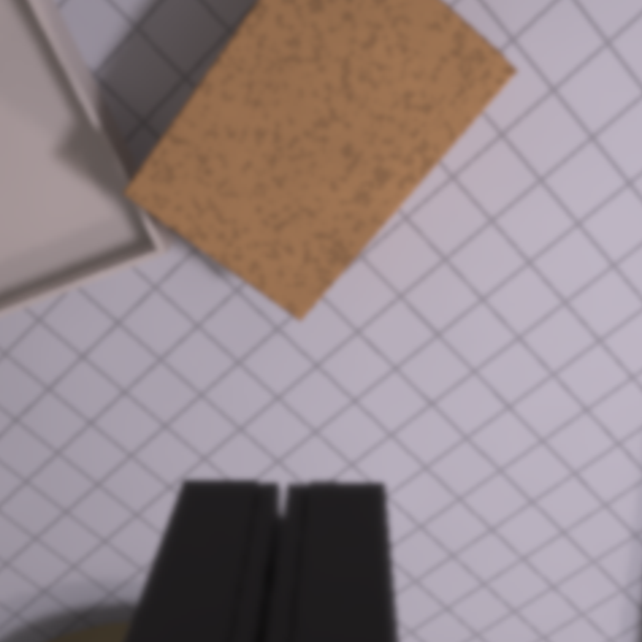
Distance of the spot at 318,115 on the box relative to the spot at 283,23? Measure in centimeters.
About 2.9 cm
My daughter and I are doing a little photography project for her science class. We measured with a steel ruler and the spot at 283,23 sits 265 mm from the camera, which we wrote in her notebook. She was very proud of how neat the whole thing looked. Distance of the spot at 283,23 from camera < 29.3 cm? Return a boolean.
True
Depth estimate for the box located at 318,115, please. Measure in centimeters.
About 27.6 cm
